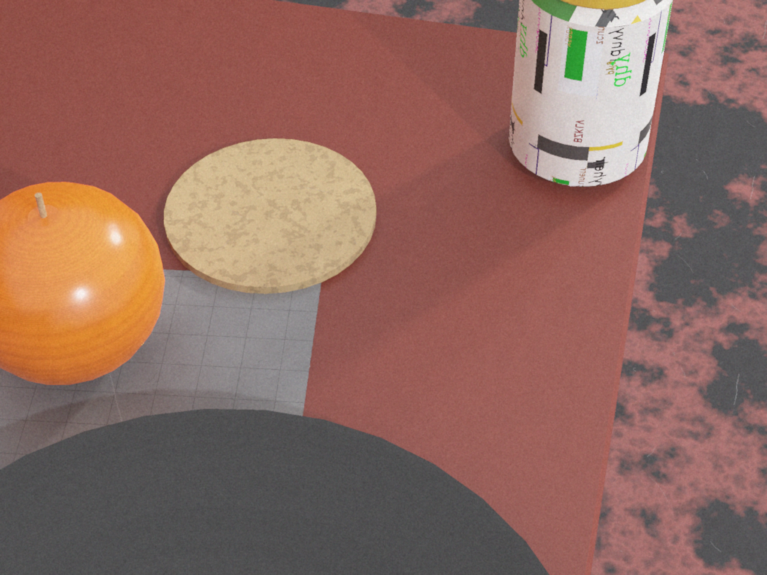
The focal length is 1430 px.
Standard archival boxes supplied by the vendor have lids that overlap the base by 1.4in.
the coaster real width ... 3.5in.
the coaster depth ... 23.9in.
